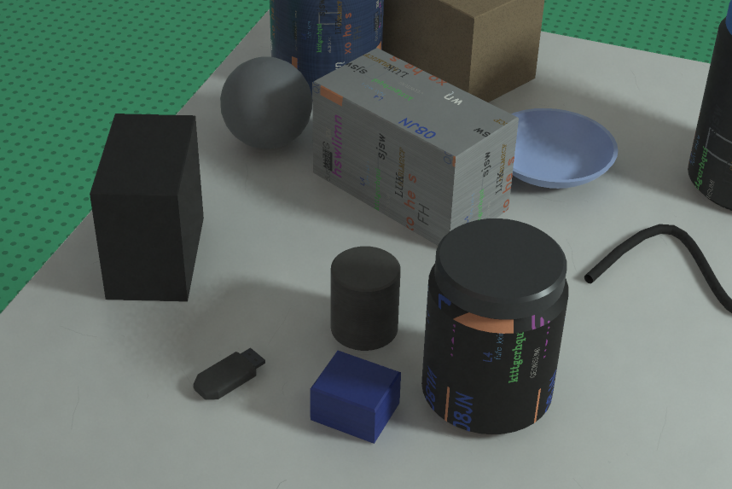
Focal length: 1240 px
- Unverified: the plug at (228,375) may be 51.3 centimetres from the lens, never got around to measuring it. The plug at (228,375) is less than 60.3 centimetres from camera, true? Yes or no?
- No.
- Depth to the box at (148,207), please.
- 73.5 centimetres.
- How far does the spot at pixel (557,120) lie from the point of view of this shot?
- 92.2 centimetres.
